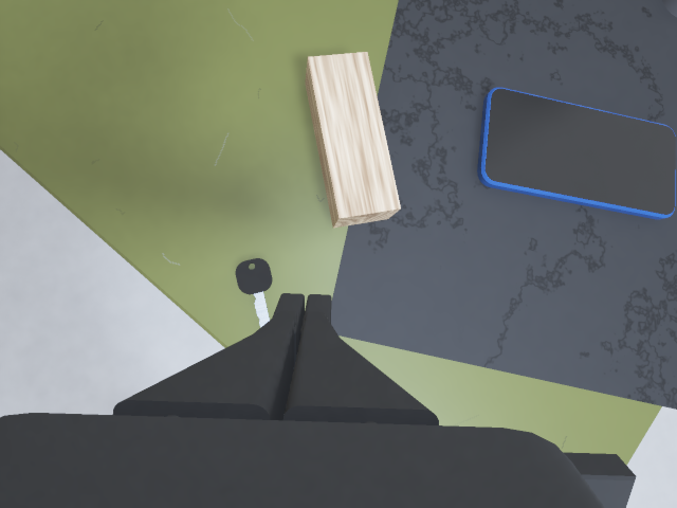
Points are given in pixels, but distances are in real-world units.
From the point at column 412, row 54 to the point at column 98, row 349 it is 826 mm.
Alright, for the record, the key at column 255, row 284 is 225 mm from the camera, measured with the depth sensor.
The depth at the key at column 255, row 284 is 225 mm.
